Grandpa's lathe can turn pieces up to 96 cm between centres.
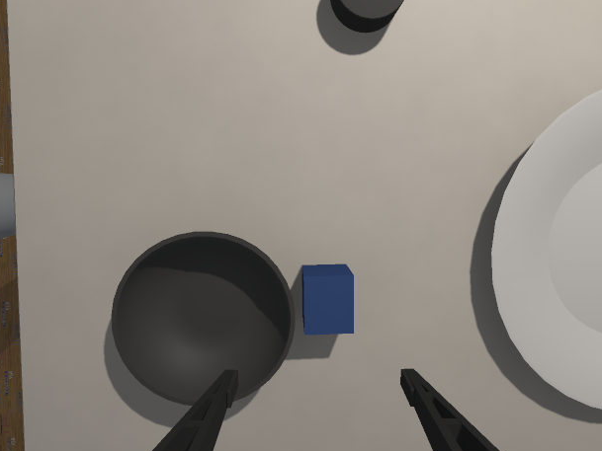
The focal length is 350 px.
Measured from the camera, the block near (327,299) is 23.3 cm away.
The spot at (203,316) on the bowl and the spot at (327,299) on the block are 9.3 cm apart.
